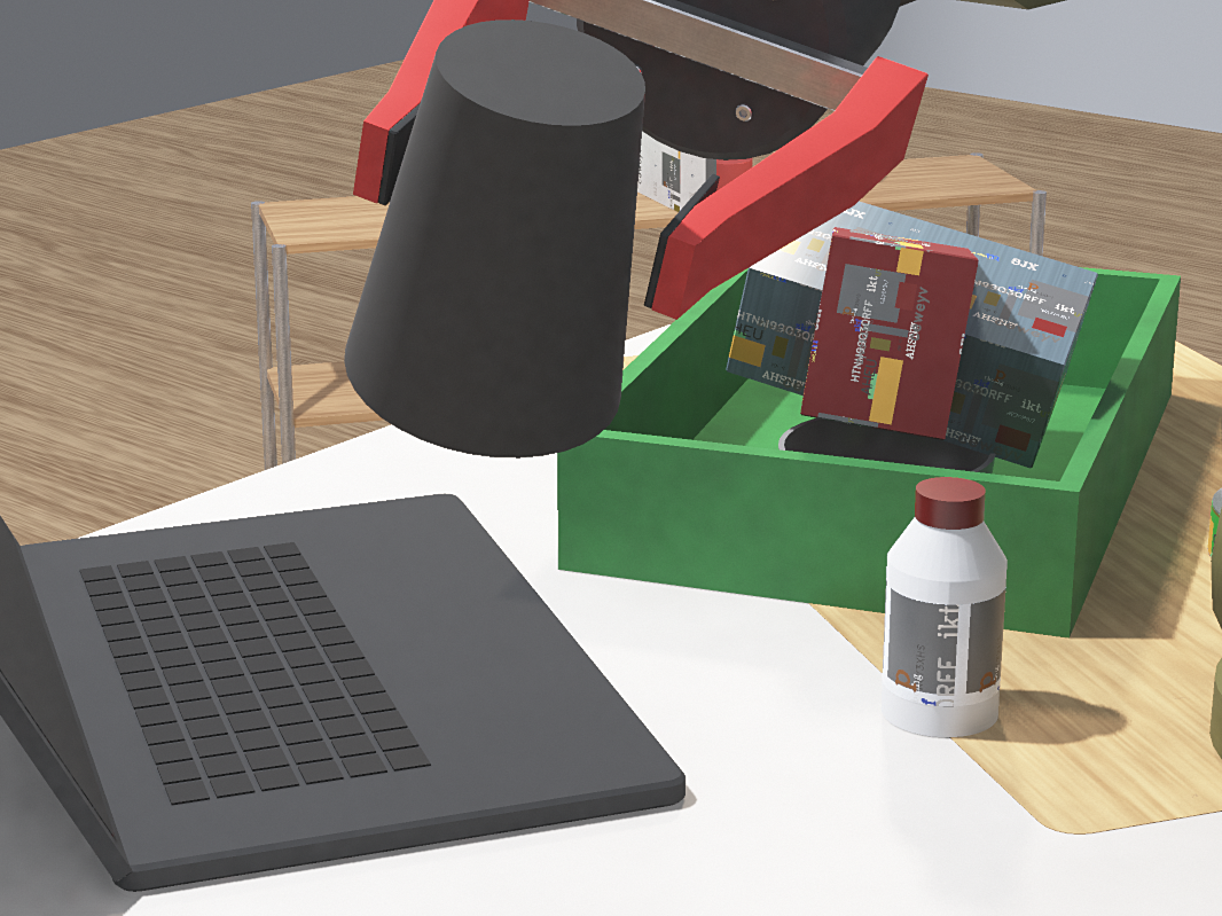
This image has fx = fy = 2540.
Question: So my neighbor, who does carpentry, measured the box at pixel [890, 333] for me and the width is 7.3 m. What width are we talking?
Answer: 7.3 m can't be right. It looks like about 7.3 cm.

